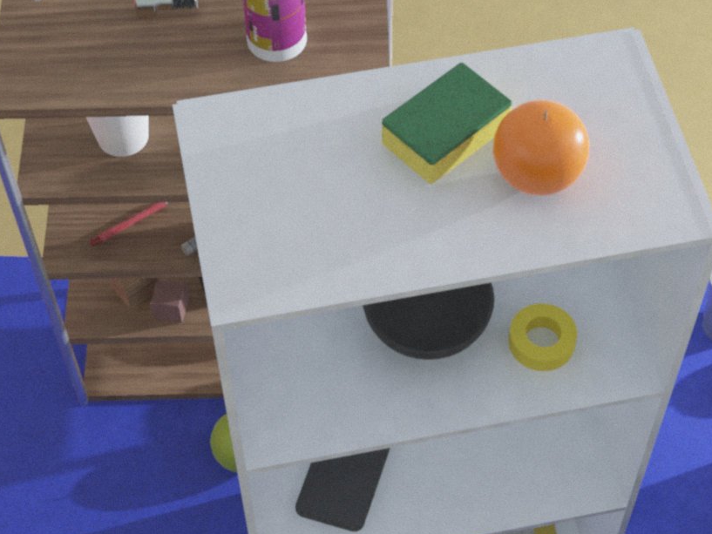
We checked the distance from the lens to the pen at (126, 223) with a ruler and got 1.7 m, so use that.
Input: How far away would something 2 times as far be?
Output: 3.4 m
